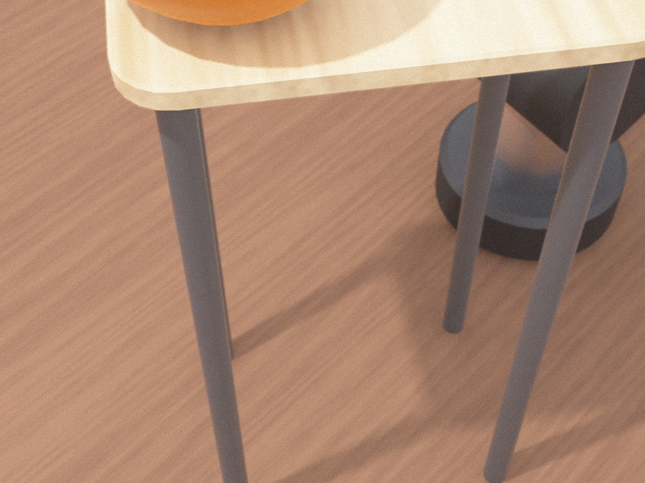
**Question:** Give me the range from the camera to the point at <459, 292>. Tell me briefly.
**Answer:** Estimated at 49.7 centimetres.

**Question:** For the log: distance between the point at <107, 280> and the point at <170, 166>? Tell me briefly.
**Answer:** Roughly 28.1 centimetres.

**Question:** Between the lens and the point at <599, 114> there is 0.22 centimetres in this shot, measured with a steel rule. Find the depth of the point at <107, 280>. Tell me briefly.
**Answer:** 54.7 centimetres, roughly.

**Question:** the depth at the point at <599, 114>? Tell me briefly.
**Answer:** 0.22 centimetres can't be right. It looks like about 28.8 centimetres.

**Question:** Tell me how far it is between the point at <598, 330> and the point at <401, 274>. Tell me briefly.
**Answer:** ~10.5 centimetres

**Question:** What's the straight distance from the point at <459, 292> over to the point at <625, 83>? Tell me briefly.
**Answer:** I get 22.7 centimetres.

